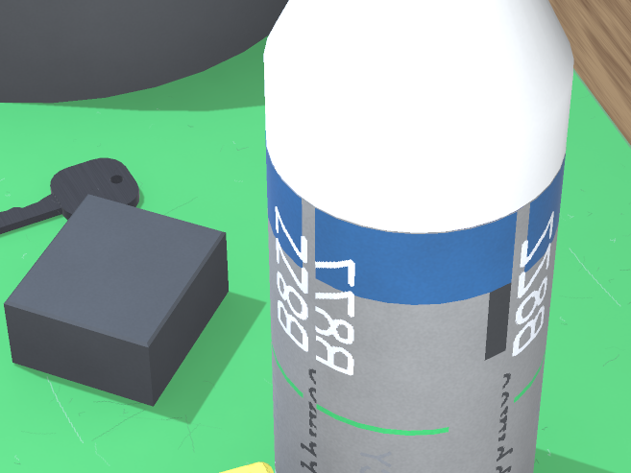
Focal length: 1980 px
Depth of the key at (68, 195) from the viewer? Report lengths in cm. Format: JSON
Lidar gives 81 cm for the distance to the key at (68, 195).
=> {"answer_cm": 81}
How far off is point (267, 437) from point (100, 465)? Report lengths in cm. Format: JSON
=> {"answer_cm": 6.1}
